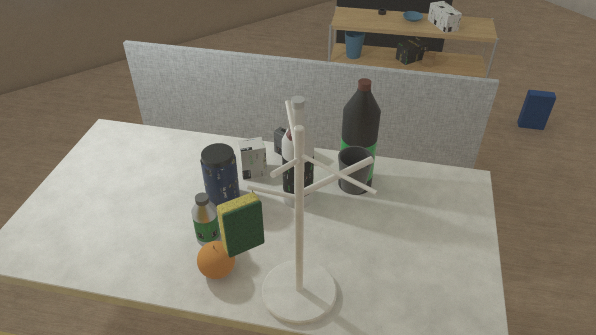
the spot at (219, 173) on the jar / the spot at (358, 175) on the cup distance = 15 in.
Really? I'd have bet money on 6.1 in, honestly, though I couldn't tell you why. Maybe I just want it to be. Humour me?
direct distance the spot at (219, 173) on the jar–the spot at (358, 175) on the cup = 15 in.
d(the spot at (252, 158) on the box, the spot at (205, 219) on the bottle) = 9.9 in.
